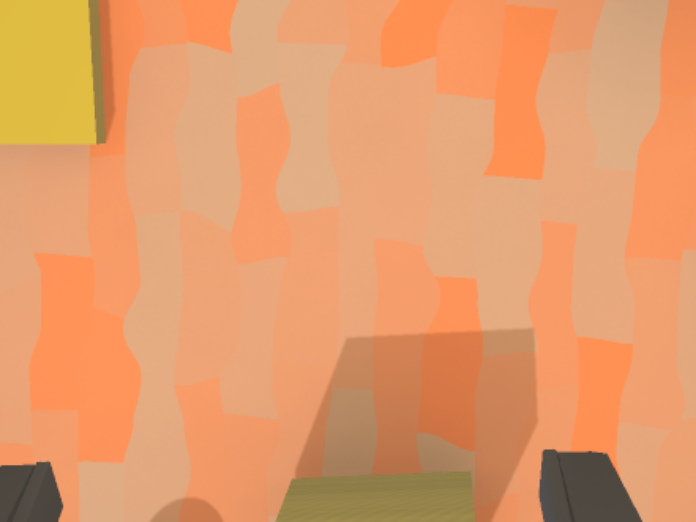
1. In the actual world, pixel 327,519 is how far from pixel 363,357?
about 4.2 cm
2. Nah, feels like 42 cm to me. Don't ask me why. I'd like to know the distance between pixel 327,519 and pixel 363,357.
about 4.2 cm
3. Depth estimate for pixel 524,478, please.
about 24.5 cm
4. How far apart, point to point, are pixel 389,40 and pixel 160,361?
about 10 cm
